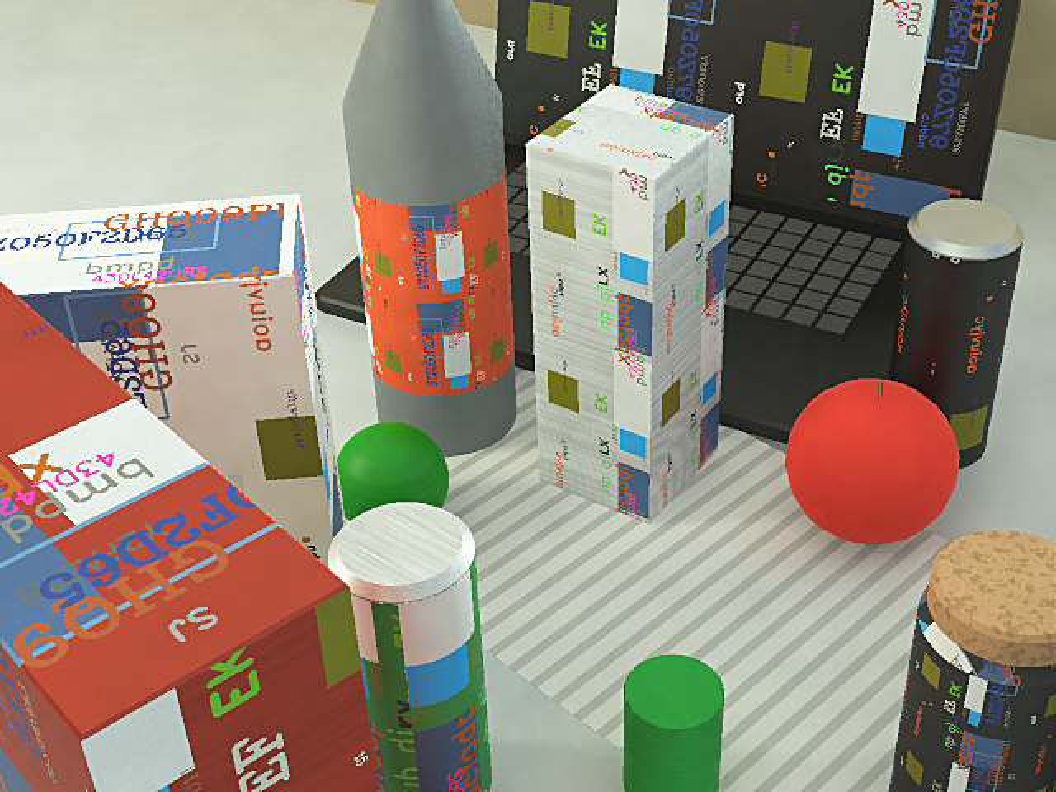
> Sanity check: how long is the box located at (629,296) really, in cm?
~20.5 cm
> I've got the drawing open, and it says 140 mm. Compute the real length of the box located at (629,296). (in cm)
14 cm
